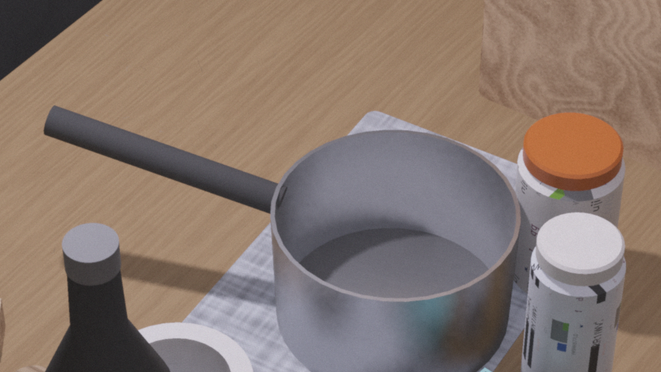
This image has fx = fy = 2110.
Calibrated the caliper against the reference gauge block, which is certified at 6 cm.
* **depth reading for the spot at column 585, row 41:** 157 cm
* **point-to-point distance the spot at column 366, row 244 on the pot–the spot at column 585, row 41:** 22 cm
